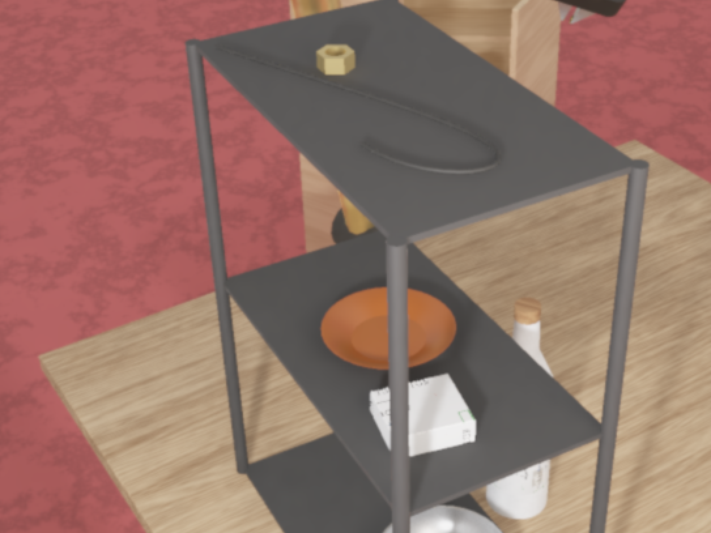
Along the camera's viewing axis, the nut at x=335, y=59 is 116.8 cm out.
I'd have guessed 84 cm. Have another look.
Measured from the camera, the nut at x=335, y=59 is 116.8 cm away.
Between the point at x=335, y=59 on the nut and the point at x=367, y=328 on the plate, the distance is 31.2 cm.
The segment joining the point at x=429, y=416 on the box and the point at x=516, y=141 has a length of 28.6 cm.
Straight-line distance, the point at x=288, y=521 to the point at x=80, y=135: 297.8 cm.
